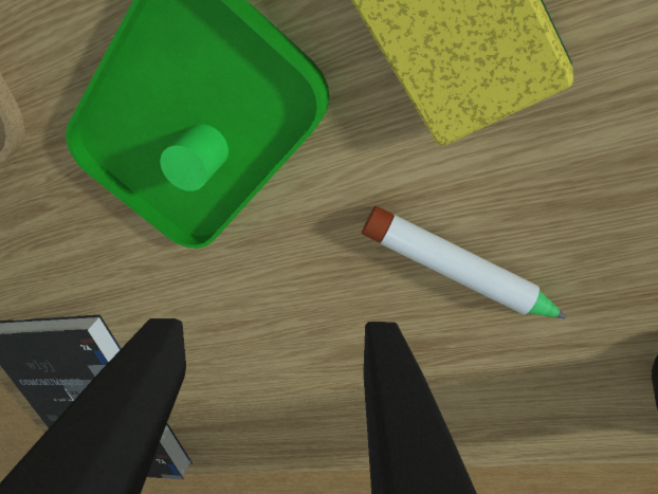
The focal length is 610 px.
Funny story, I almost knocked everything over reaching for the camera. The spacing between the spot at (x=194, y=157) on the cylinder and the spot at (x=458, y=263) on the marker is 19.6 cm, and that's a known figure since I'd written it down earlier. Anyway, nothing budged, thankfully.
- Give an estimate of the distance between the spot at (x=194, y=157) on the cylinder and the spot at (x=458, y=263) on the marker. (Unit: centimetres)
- 19.6 cm.
